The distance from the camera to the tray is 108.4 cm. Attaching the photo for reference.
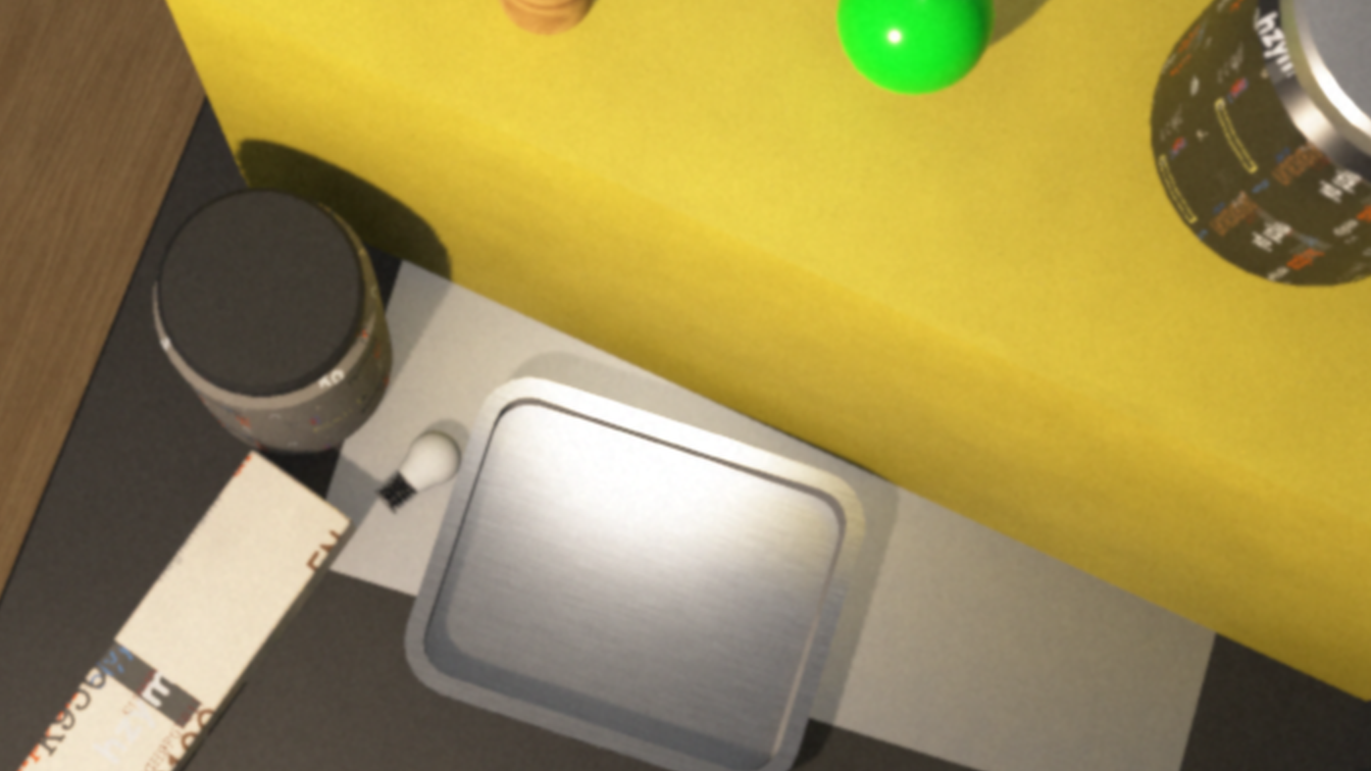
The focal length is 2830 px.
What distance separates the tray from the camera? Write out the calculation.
Distance from the camera = 108.4 cm (as stated)
No estimate is needed, so the answer is 108.4 cm.
